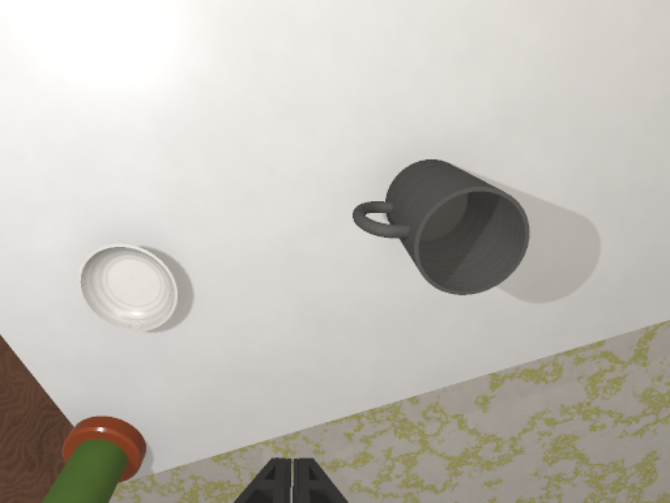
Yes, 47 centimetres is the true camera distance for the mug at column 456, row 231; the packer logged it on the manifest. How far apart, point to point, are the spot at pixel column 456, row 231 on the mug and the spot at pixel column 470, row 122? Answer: Approx. 12 centimetres
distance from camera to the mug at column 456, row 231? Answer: 47 centimetres
